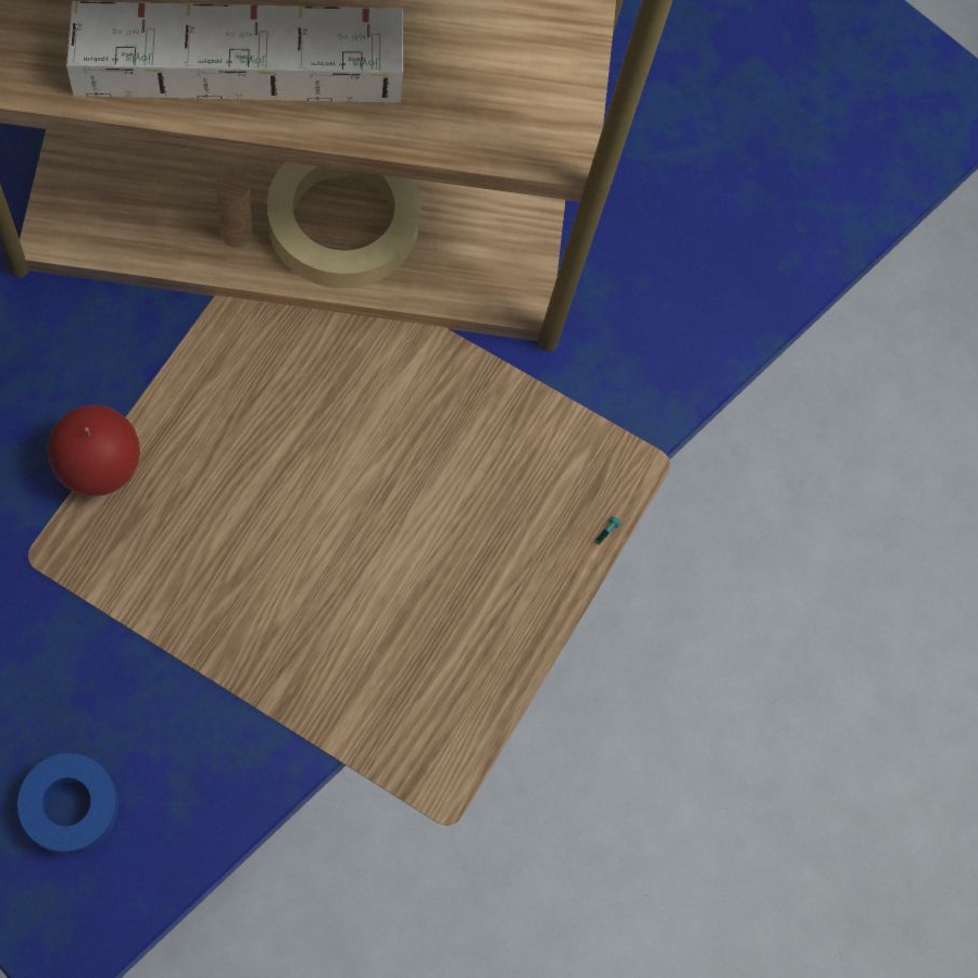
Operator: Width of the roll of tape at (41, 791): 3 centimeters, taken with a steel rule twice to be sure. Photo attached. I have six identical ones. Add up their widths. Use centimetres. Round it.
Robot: It works out to 18 centimeters.
